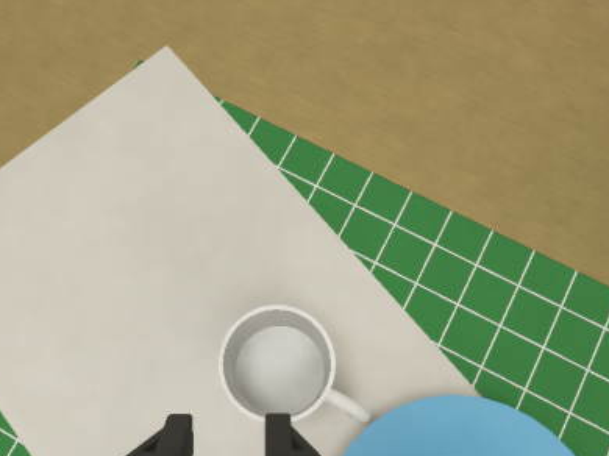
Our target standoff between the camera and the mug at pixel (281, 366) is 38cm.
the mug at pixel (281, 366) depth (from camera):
51.8cm
